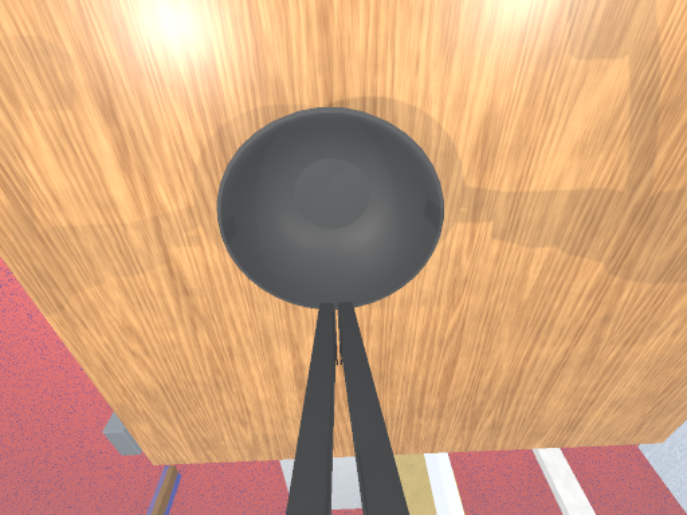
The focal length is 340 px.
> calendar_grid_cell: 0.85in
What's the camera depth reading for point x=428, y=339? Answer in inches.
approx. 18.4in
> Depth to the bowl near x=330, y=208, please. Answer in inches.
approx. 13.5in
